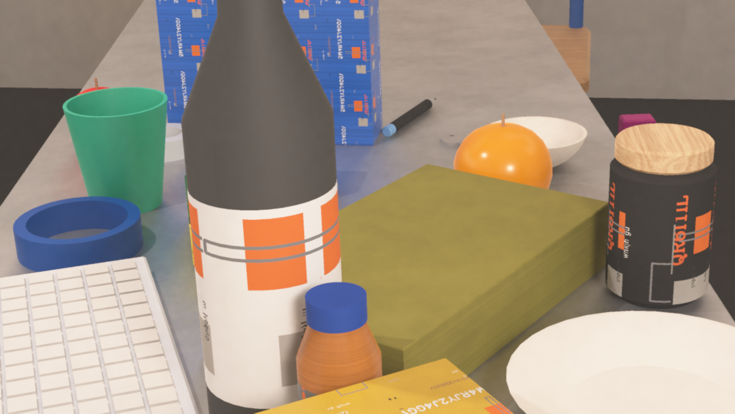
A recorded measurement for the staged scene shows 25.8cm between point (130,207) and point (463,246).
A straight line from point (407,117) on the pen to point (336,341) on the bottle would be 55cm long.
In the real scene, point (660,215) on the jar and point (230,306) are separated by 27.3cm, point to point.
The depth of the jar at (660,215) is 69.2cm.
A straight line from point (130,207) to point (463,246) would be 25.8cm long.
